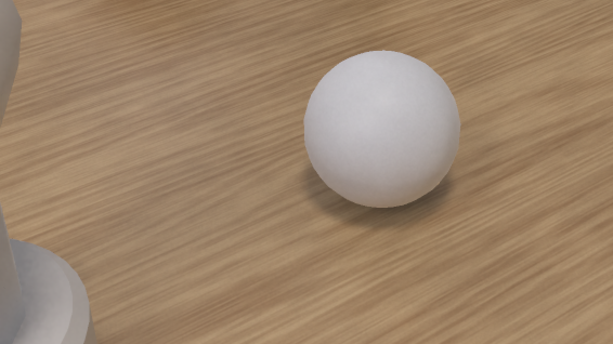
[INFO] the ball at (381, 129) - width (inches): 2.1
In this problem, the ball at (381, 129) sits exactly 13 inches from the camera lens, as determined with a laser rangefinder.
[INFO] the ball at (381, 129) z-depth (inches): 13
